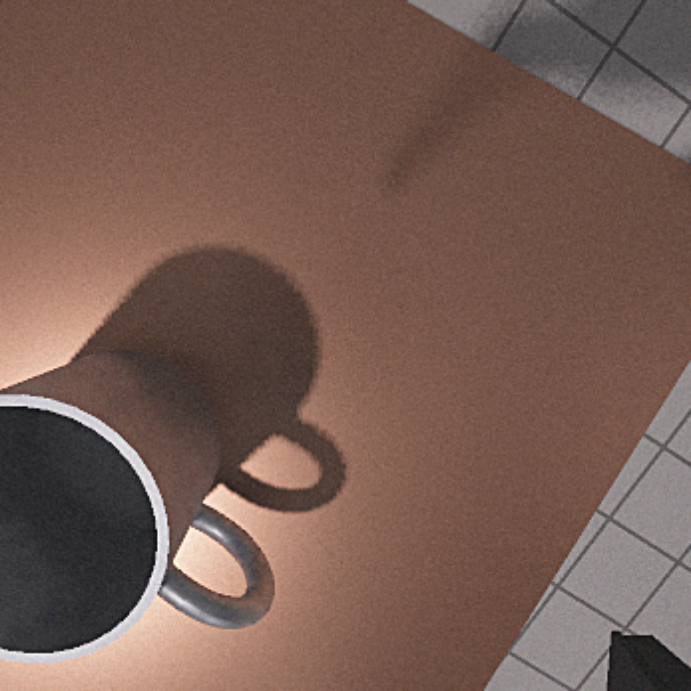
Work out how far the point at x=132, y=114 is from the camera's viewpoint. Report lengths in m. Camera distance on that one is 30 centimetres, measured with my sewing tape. 0.3
